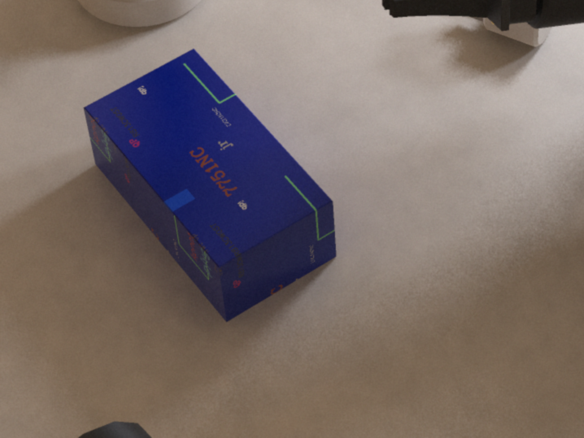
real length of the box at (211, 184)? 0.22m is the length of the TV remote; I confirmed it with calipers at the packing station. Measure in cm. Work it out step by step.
Depth ~ 140.2 cm
Edge pixels: (130, 82), (295, 280)
Apparent size = sqrt((295 - 130)**2 + (280 - 82)**2) = 258 px
Focal length ~ 2010 px
True size = depth * apparent size / focal length = 140.2 * 258 / 2010 = 18.0 cm
